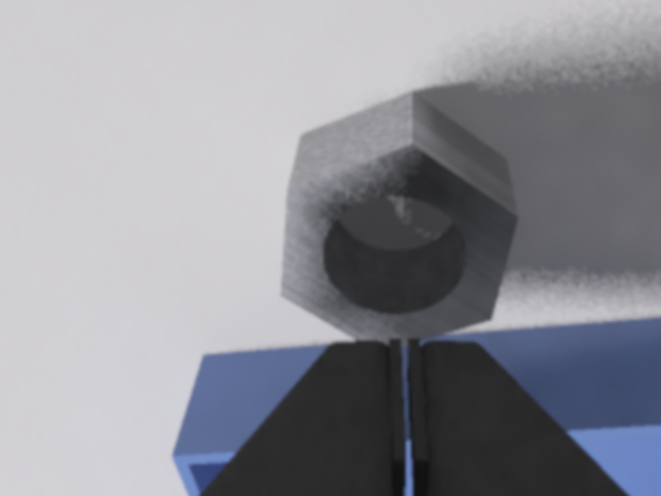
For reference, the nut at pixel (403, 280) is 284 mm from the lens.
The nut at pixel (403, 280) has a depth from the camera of 284 mm.
